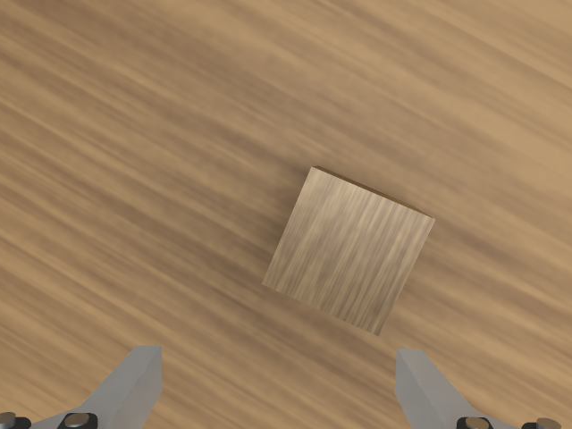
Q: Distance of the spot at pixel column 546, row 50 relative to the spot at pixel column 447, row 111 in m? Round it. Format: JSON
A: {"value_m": 0.05}
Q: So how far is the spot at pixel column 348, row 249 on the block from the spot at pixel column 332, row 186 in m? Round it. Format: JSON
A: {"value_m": 0.02}
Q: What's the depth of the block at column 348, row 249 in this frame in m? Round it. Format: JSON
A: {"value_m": 0.16}
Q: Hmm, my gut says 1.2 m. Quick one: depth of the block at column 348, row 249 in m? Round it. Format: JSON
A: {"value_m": 0.16}
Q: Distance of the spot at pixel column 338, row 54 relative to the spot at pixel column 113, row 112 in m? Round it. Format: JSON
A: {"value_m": 0.11}
